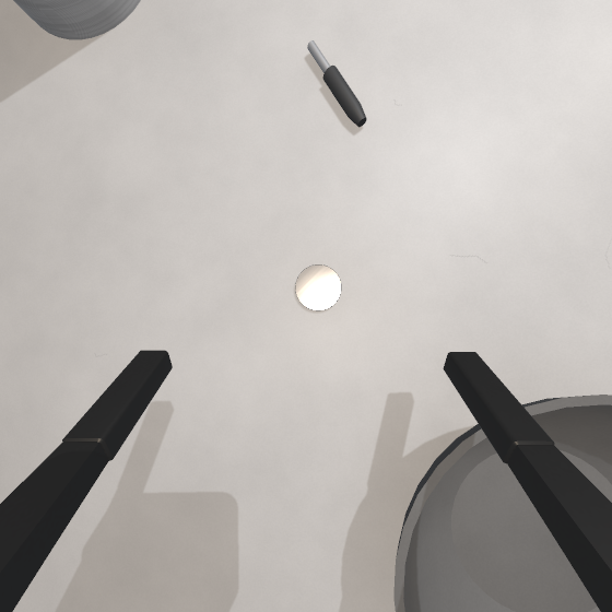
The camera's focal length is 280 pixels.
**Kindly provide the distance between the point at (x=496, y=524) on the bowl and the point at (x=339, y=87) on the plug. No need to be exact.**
Roughly 20 cm.

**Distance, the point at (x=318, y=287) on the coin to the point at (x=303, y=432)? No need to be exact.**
Roughly 7 cm.

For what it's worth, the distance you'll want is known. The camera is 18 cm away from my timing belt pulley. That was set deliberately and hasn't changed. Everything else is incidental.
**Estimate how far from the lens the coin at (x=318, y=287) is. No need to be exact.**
Roughly 13 cm.

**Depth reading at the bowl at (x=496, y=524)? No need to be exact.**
Roughly 11 cm.

